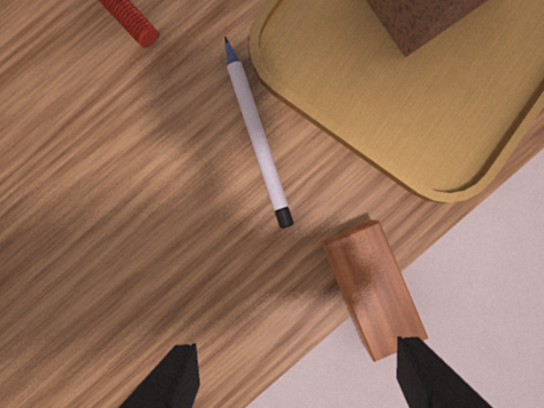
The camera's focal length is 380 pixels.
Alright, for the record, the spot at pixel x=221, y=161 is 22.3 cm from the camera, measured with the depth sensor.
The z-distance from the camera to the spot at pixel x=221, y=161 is 22.3 cm.
